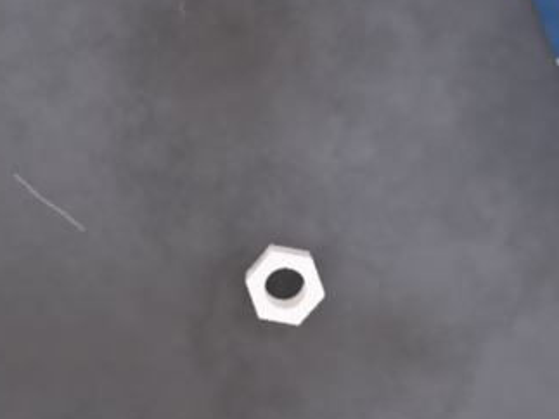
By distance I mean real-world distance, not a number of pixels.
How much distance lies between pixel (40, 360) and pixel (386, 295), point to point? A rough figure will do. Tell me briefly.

Around 9 cm.

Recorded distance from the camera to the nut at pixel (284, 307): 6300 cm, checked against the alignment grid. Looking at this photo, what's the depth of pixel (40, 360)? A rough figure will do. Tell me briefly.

22 cm.

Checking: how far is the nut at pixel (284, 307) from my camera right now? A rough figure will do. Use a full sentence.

Roughly 21 cm. The 6300 cm figure must have the wrong number or unit.

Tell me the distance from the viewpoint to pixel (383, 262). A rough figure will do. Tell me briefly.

Looks like 21 cm.

